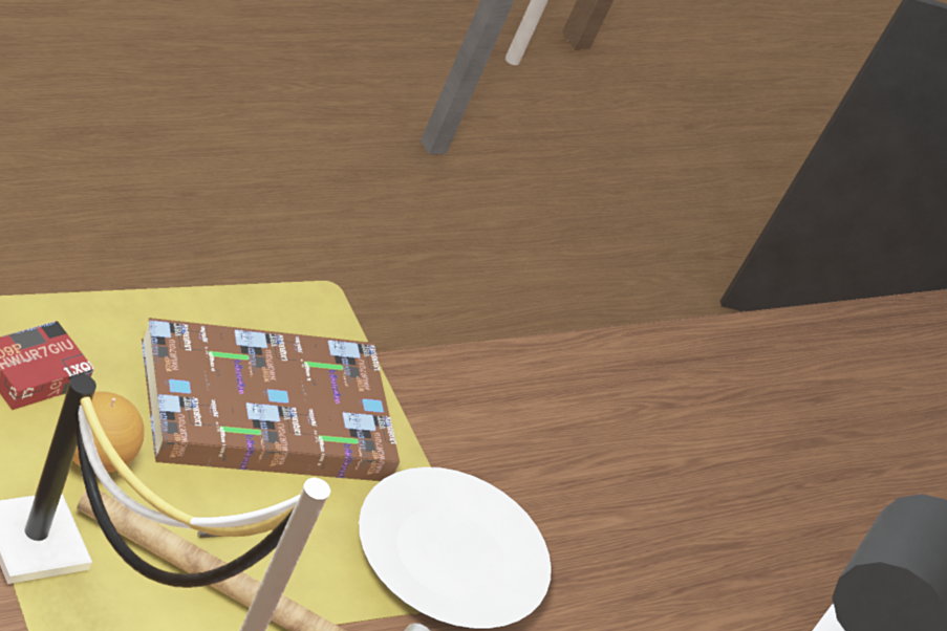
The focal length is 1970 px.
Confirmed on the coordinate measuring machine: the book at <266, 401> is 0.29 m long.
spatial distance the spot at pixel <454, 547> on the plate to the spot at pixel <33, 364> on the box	0.52 m.
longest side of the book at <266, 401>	0.29 m.
